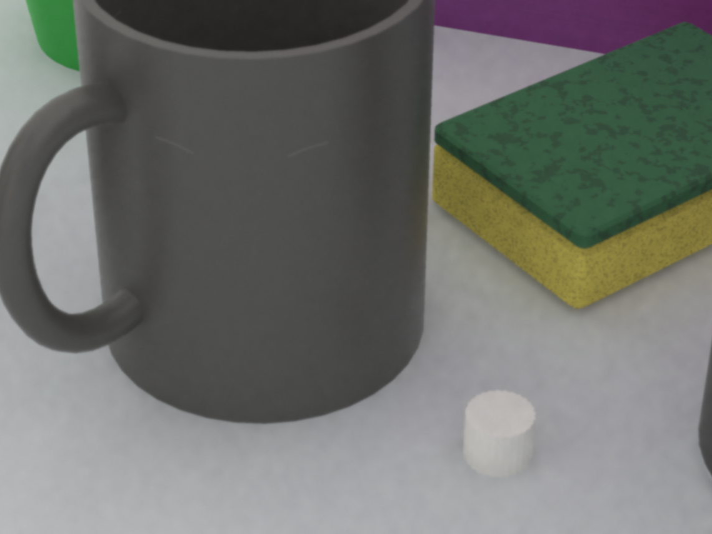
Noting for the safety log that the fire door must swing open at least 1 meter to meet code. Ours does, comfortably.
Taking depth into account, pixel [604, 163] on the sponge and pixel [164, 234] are 0.139 meters apart.
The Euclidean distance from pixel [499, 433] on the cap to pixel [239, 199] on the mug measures 0.087 meters.
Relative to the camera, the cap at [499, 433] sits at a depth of 0.468 meters.
